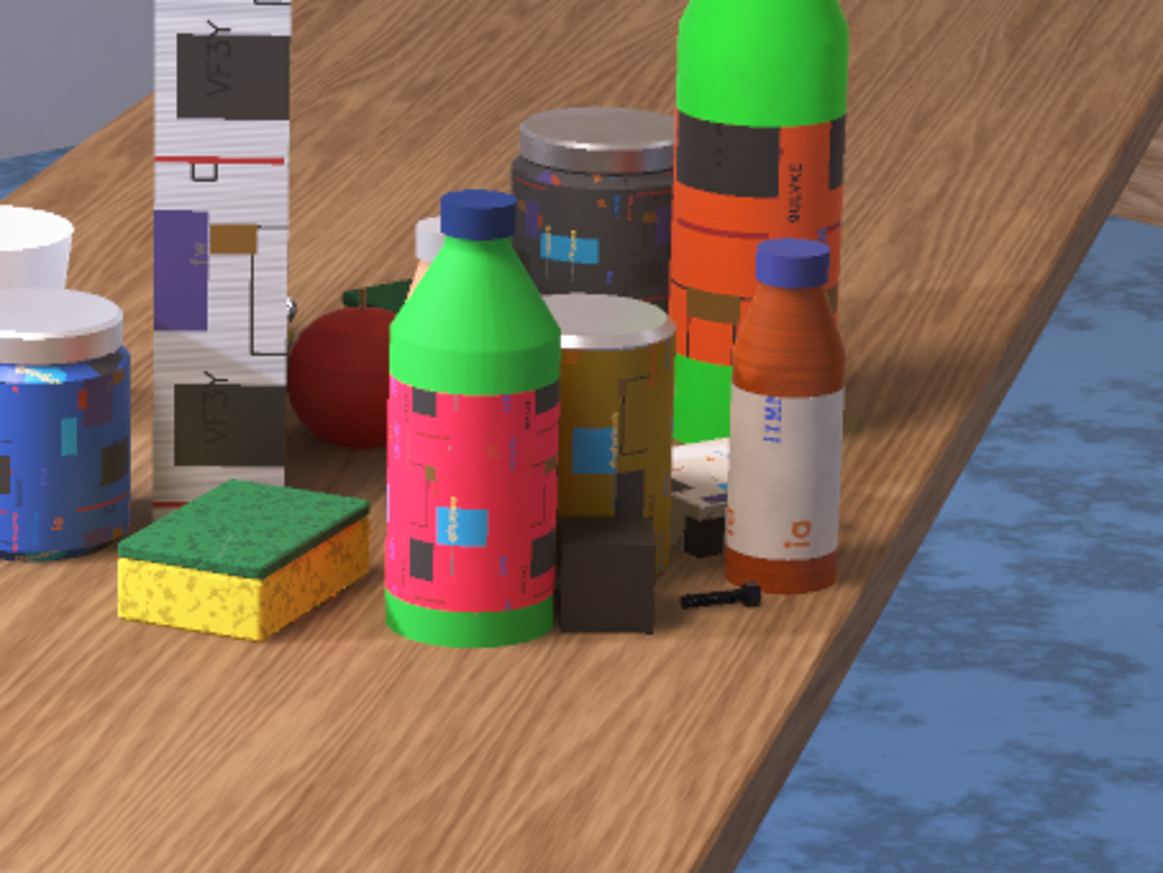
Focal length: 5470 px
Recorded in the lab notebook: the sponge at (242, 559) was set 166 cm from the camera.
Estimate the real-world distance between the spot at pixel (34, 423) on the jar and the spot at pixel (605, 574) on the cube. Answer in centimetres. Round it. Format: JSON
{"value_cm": 19}
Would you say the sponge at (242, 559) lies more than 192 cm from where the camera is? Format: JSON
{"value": false}
